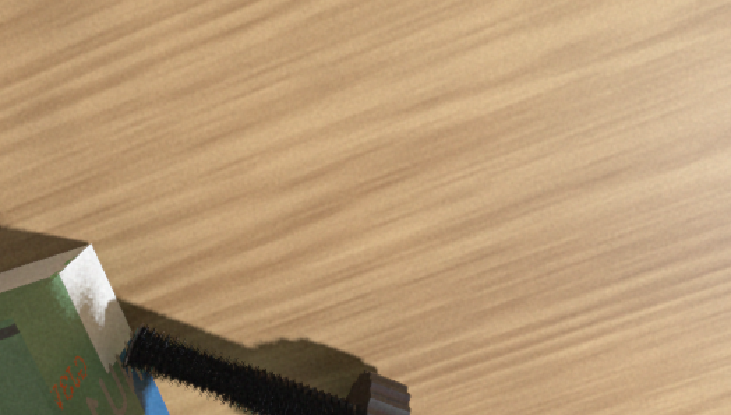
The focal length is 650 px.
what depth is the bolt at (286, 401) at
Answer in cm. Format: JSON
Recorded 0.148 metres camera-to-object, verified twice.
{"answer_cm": 14.8}
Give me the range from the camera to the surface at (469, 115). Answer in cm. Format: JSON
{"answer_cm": 14.7}
